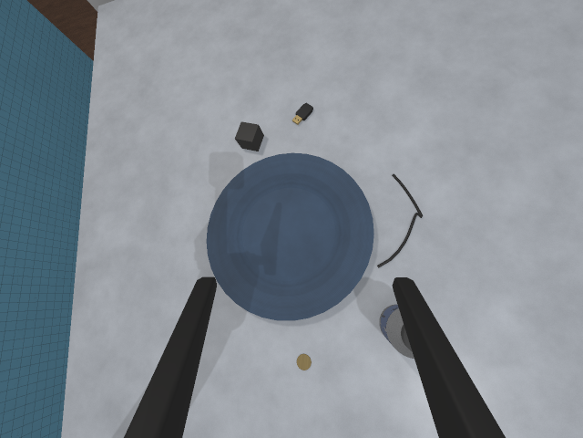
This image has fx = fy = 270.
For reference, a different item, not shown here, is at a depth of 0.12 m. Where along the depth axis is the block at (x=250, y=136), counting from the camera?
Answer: Approx. 0.422 m
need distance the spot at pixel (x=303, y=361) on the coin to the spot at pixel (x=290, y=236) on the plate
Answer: Approx. 0.164 m
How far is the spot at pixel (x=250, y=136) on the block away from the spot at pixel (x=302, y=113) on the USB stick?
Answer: Approx. 0.094 m
